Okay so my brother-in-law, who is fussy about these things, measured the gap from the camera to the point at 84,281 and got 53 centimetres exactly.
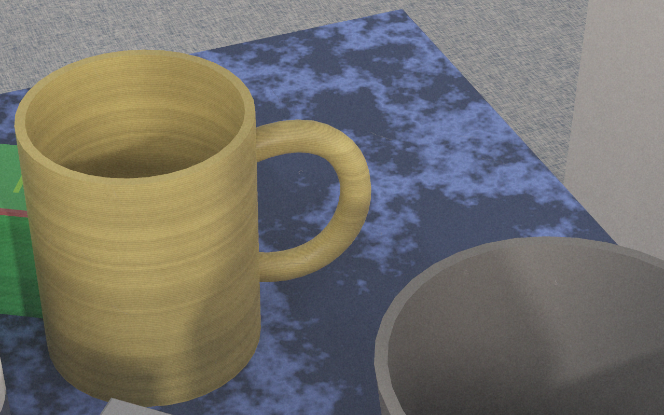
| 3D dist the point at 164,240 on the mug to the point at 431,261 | 15.9 centimetres |
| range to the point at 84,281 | 53 centimetres |
